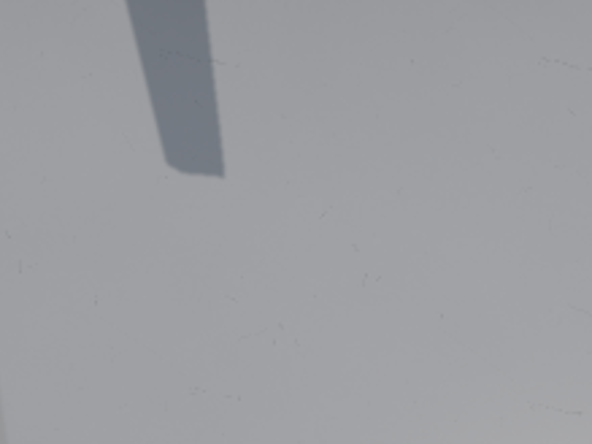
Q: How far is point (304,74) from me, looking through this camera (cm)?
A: 15.9
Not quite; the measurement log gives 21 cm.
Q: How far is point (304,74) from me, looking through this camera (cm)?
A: 21
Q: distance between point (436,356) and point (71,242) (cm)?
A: 7.9
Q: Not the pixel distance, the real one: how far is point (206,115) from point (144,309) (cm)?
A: 4.5
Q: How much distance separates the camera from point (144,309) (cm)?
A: 23.4
